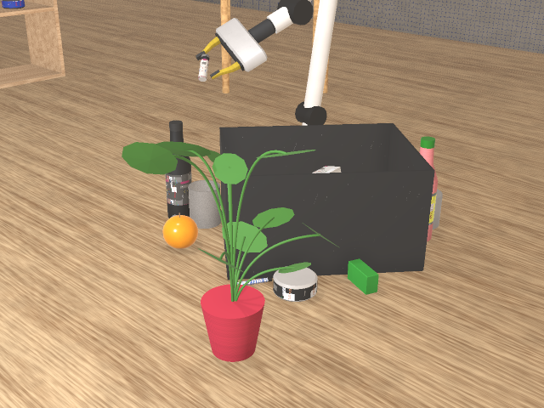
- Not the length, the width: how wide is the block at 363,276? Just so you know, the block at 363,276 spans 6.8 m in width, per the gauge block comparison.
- That 6.8 m doesn't fit this picture. I'd estimate 0.04 m.
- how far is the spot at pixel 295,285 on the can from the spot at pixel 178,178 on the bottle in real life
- My estimate is 0.44 m.
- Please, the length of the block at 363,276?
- Estimated 0.07 m.
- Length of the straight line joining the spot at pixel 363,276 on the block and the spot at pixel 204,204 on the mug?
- About 0.42 m.
